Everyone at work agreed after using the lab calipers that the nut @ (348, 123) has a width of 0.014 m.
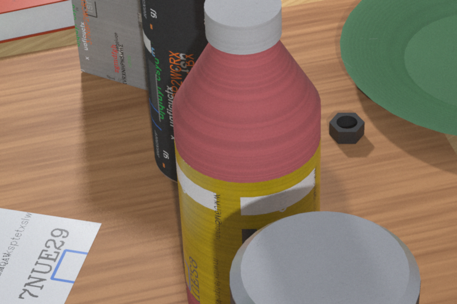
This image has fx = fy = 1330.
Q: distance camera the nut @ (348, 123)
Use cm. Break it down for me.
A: Actual size ≈ 1.4 cm (as stated)
Edges: (329, 128), (364, 128)
Size in the image = 364 − 329 = 35 px
Distance = focal length × actual size / size in the image = 1330 × 1.4 / 35 = 53.2 cm
